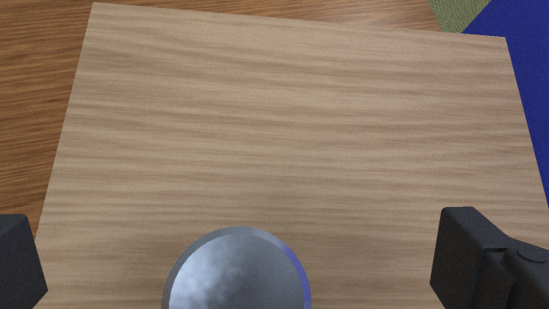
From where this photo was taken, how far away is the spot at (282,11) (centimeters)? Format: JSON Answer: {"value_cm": 36}
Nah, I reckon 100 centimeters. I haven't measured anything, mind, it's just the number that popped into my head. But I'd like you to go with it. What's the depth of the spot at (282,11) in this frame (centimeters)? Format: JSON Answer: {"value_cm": 36}
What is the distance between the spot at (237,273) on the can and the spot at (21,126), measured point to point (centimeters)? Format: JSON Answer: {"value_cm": 25.4}
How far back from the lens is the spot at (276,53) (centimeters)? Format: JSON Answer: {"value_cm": 33.8}
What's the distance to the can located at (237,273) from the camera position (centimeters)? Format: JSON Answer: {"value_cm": 15.2}
